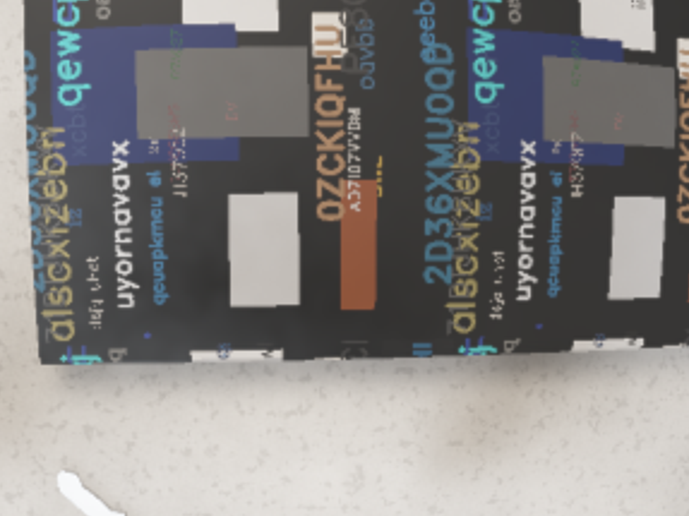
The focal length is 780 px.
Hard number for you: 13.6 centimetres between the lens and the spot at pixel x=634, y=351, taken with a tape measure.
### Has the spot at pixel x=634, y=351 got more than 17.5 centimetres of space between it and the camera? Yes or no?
No.

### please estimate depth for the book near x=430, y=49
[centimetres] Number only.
11.2

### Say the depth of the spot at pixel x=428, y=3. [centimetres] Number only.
11.1

